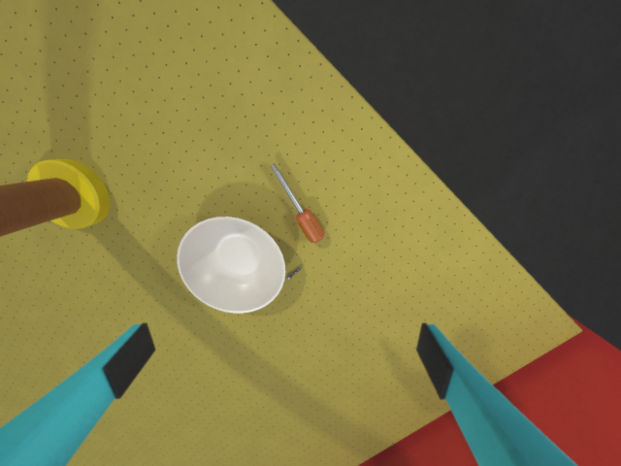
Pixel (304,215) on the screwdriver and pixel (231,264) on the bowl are 13.8 centimeters apart.
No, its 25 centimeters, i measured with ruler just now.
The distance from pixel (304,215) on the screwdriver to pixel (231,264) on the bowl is 25 centimeters.
